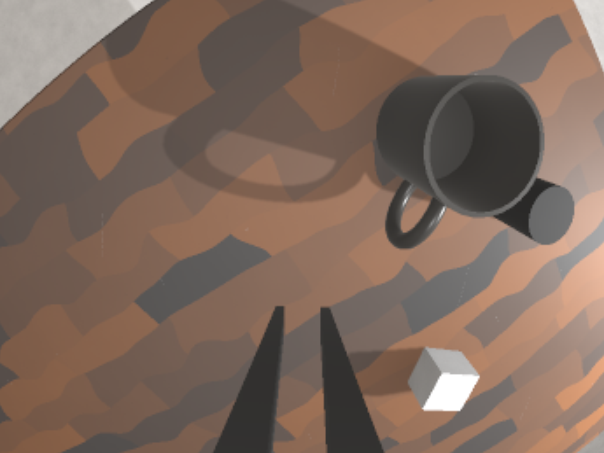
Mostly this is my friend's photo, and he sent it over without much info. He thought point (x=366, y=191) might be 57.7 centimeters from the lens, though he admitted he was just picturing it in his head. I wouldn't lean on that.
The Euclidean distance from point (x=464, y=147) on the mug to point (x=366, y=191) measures 7.7 centimeters.
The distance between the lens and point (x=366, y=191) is 29 centimeters.
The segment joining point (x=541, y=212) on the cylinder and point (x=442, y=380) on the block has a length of 14.7 centimeters.
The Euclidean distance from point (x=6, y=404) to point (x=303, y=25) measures 41.3 centimeters.
